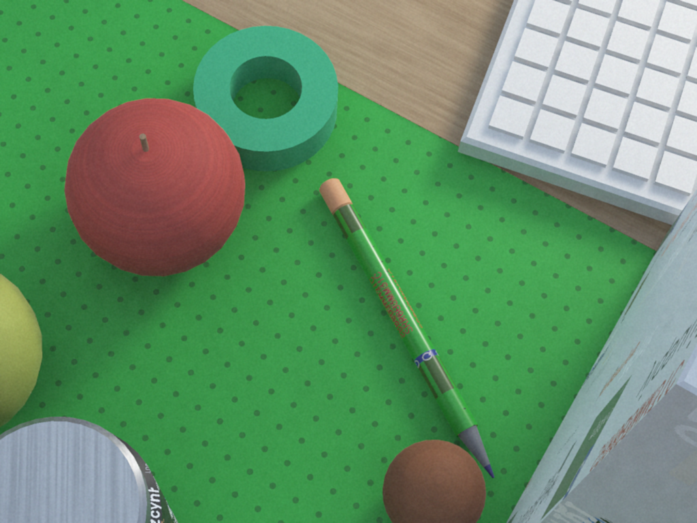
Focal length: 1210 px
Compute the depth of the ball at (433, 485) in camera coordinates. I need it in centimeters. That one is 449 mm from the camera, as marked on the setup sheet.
44.9
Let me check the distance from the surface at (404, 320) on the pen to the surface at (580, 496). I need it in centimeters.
23.4
